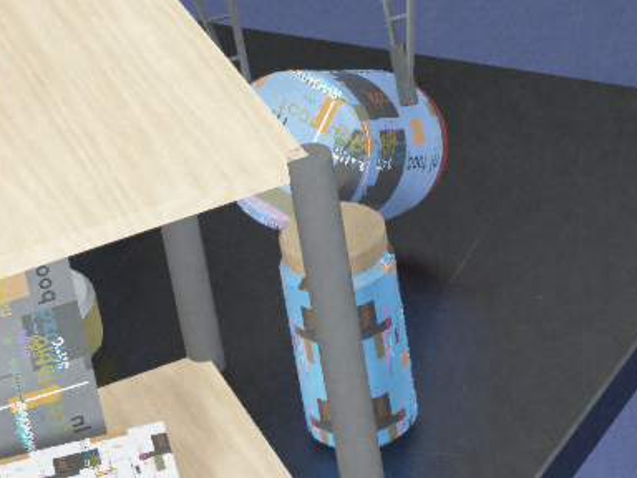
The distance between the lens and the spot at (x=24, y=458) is 1.49 metres.
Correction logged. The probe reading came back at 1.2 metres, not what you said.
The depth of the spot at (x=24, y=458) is 1.2 metres.
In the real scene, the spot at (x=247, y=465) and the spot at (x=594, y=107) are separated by 0.33 metres, point to point.
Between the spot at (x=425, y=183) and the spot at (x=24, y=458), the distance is 0.27 metres.
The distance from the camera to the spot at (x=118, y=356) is 1.36 metres.
